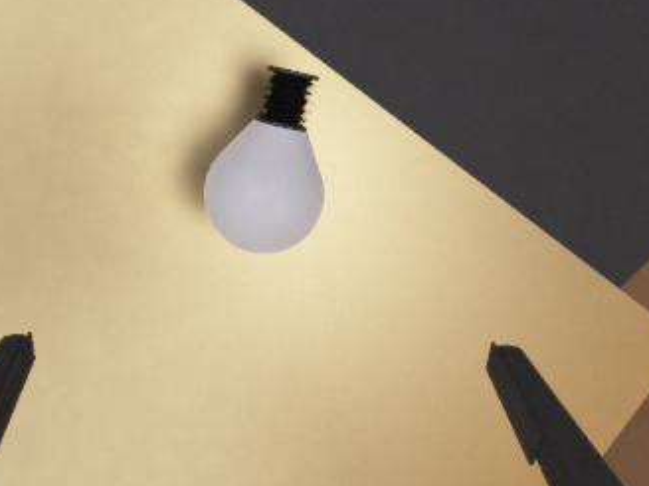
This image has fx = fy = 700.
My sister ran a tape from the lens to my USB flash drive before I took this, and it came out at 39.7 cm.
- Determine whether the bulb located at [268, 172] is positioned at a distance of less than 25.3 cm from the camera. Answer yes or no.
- Yes.
